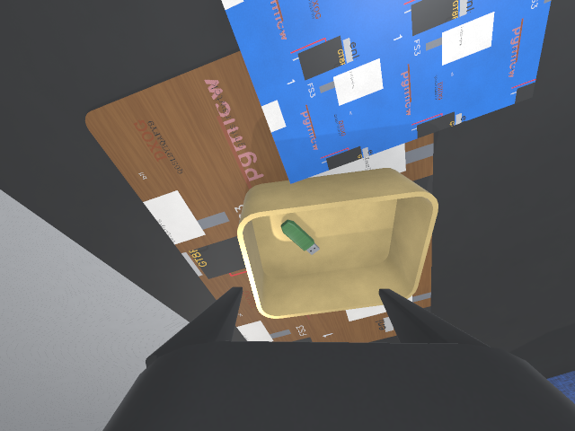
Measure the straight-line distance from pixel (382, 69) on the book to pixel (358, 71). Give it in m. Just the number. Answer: 0.018
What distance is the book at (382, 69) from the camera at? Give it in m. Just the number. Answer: 0.163
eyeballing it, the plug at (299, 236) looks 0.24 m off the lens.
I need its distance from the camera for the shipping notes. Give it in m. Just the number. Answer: 0.241
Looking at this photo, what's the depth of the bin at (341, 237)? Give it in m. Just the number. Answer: 0.257
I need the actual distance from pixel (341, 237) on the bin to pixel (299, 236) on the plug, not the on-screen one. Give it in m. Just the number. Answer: 0.052
